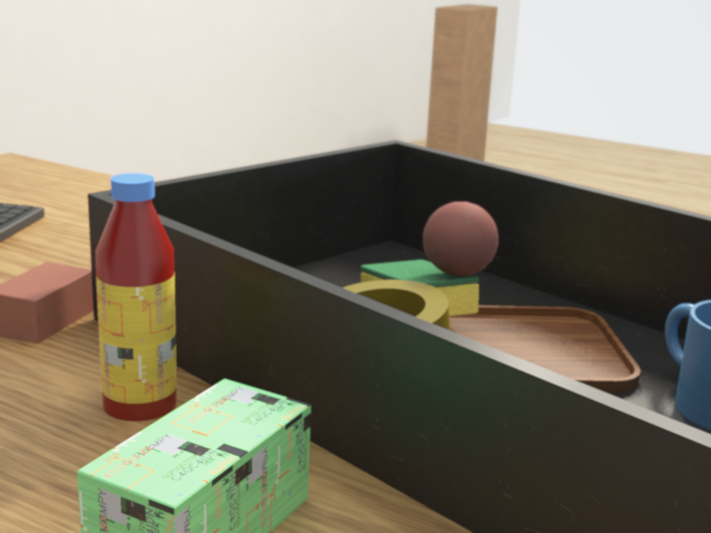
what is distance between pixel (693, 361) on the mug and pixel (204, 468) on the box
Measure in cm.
40.4
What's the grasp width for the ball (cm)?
6.5
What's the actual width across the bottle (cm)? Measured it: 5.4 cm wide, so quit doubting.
5.4
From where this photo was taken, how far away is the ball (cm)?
84.8
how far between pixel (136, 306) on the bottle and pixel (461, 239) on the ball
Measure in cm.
29.3
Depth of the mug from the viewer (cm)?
75.4
